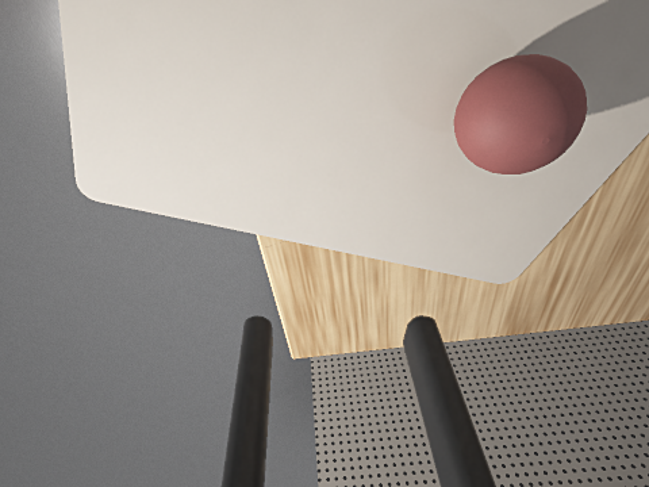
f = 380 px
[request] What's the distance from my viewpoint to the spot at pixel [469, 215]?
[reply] 272 mm.
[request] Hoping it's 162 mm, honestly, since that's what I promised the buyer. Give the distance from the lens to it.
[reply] 272 mm.
